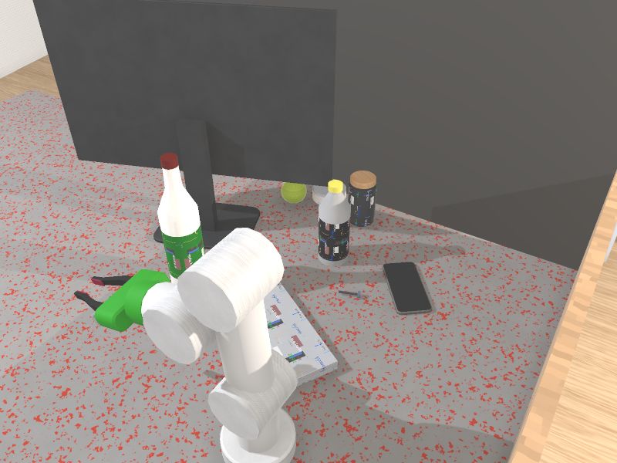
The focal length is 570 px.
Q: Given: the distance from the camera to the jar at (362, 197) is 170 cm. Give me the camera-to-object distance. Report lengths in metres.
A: 1.7 meters.
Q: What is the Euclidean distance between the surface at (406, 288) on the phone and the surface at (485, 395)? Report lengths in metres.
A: 0.361 meters.
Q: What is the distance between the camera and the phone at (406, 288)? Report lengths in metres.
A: 1.538 meters.
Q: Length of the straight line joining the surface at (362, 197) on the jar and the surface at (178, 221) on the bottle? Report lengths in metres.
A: 0.577 meters.
